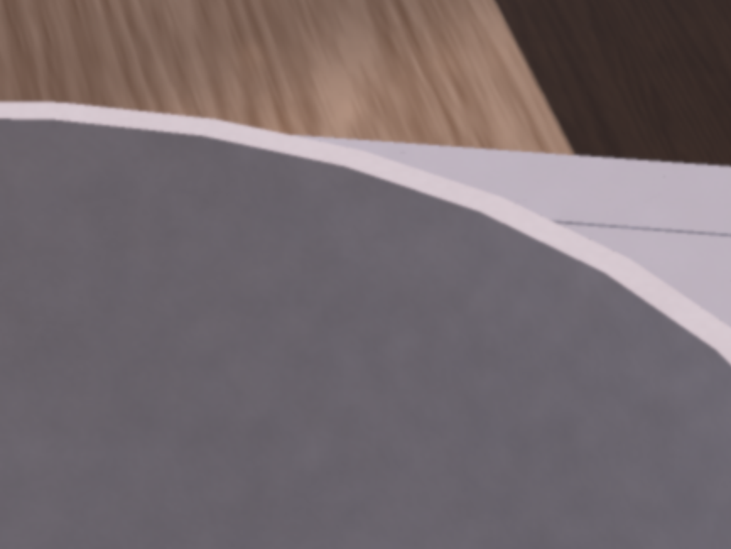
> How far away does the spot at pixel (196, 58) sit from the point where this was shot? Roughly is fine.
The spot at pixel (196, 58) sits about 119 cm away.
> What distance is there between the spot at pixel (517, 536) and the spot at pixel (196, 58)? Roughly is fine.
Looks like 90 cm.
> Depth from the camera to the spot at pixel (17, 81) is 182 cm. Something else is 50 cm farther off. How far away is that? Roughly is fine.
It works out to 232 cm.
